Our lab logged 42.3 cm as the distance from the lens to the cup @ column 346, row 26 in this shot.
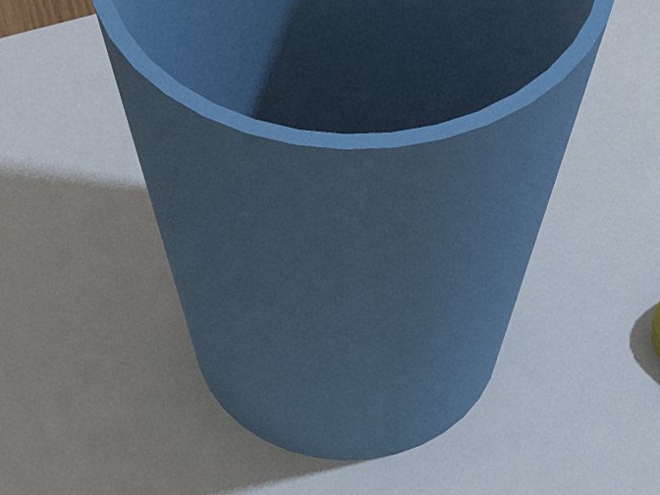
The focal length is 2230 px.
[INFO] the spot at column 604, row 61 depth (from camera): 48.9 cm.
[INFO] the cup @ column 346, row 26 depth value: 42.3 cm.
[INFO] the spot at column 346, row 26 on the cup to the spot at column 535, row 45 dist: 4.3 cm.
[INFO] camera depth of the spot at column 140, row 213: 46.2 cm.
